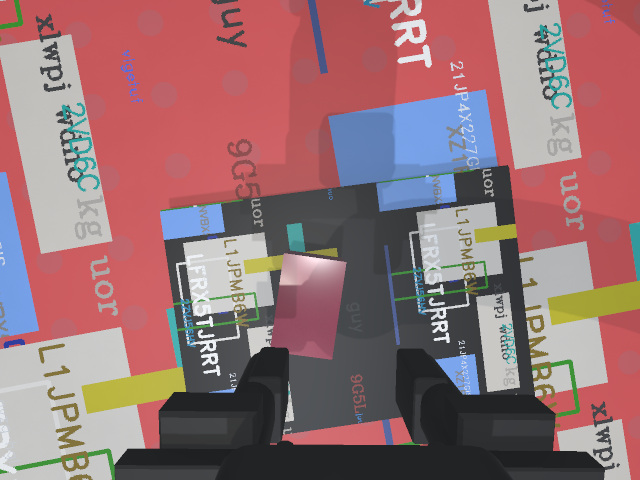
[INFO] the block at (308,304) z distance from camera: 15.8 centimeters
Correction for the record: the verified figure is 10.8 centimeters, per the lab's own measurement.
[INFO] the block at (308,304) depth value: 10.8 centimeters
